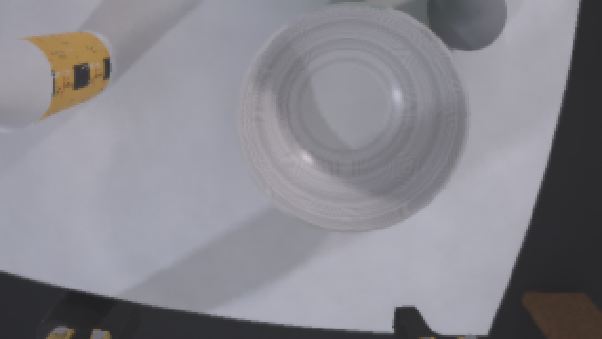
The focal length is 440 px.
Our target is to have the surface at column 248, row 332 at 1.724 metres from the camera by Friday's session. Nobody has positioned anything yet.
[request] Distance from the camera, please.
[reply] 1.538 metres
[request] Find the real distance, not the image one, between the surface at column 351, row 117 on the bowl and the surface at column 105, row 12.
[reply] 0.243 metres
